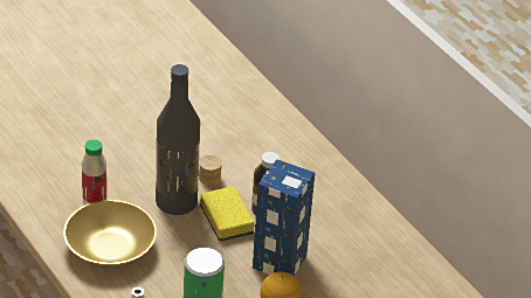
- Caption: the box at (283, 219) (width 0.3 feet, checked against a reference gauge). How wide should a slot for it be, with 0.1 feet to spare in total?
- 0.4 feet
